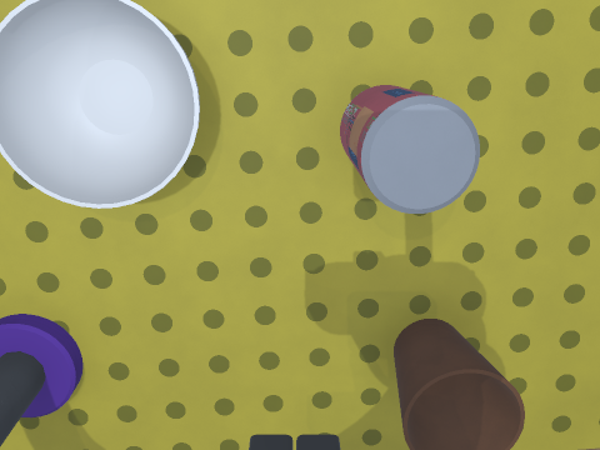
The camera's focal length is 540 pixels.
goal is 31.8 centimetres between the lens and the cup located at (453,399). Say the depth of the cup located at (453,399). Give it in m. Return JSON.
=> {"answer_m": 0.445}
